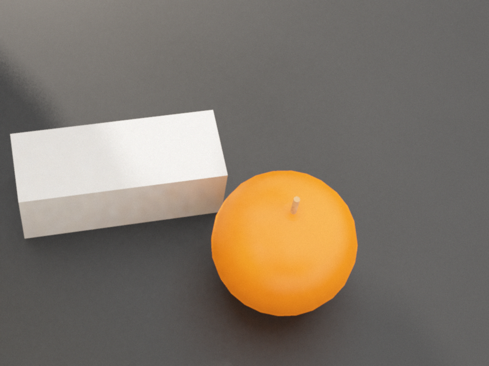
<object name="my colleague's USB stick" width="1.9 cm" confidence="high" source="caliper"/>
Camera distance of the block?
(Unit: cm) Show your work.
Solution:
True span: about 4.5 cm
Edge pixels: (114, 121), (127, 224)
Apparent span = sqrt((127 - 114)^2 + (224 - 121)^2) = 104 px
Focal length: about 1100 px
Distance from the camera = focal length * true span / apparent span = 1100 * 4.5 / 104 = 47.6 cm
